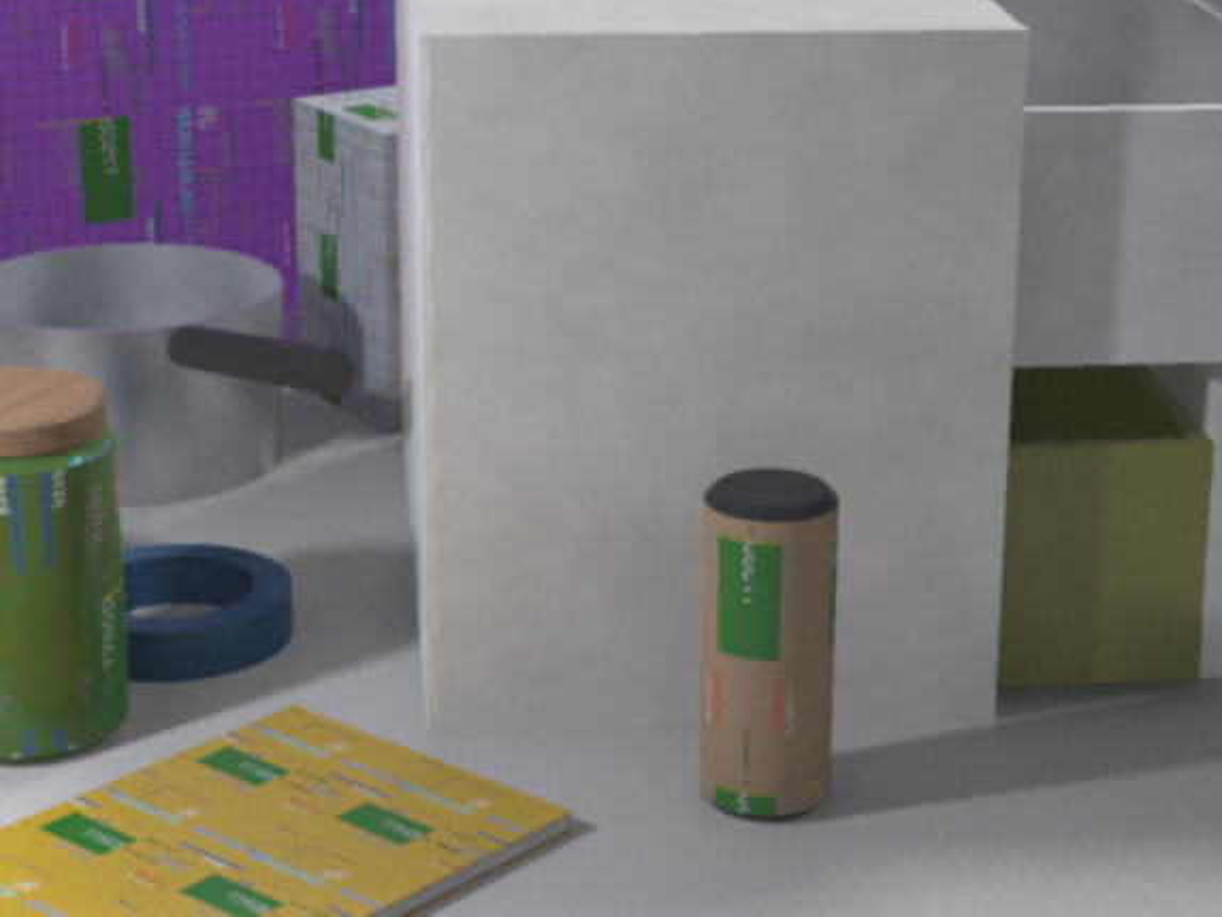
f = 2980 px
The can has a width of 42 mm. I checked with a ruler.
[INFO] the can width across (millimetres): 42
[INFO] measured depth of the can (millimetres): 953
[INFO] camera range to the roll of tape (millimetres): 1077
